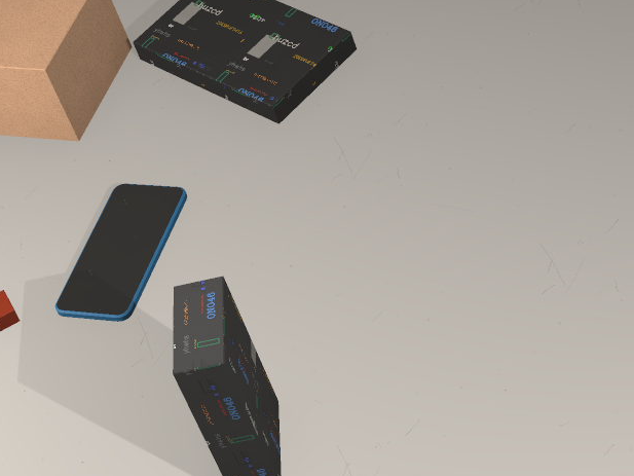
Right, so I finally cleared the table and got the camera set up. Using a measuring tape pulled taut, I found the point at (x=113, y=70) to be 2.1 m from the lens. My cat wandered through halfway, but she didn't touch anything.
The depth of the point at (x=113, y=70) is 2.1 m.
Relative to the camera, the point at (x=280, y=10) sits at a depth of 2.1 m.
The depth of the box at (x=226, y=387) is 1.6 m.
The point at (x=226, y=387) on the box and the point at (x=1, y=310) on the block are 0.4 m apart.
